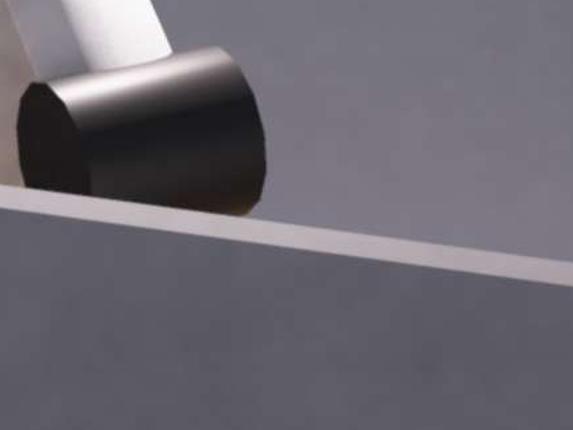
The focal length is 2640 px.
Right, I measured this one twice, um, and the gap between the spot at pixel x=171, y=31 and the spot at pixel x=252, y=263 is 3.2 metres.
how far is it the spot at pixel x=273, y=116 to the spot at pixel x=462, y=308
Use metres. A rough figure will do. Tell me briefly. It comes to 3 metres.
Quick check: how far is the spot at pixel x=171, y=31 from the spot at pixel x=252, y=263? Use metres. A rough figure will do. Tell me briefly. 3.2 metres, going by the figure you gave.
